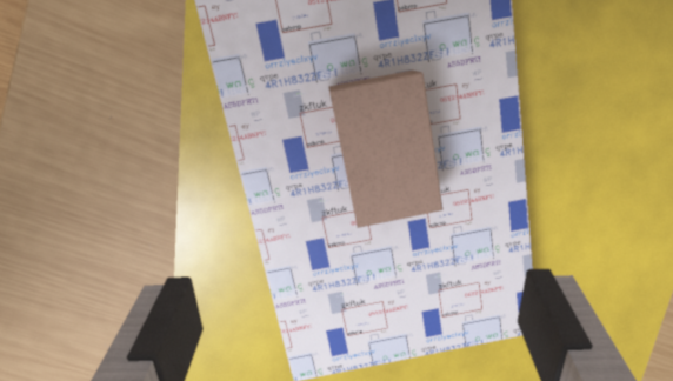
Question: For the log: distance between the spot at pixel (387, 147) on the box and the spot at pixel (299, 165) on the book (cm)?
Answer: Roughly 5.6 centimetres in a straight line.

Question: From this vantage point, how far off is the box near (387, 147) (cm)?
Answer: About 24.4 centimetres from the camera.

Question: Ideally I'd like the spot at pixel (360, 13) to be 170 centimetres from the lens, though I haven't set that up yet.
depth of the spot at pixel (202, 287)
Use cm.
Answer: I'd estimate 31.9 centimetres.

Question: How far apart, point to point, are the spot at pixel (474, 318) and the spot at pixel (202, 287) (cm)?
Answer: Close to 17.2 centimetres.

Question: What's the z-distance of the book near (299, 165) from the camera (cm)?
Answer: Maybe 27.5 centimetres.

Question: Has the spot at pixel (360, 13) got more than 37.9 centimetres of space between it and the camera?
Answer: no

